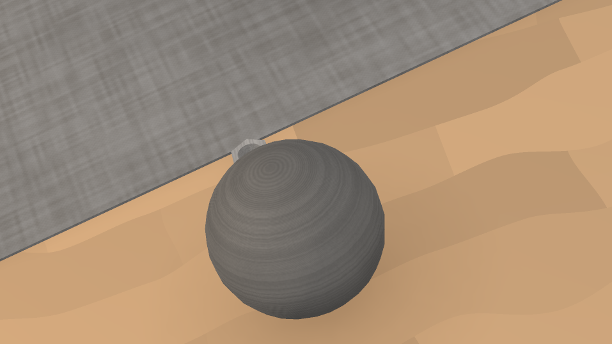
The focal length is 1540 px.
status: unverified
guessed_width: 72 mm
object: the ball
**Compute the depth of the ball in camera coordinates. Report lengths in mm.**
It's roughly 456 mm from the lens.

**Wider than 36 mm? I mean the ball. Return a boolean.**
true

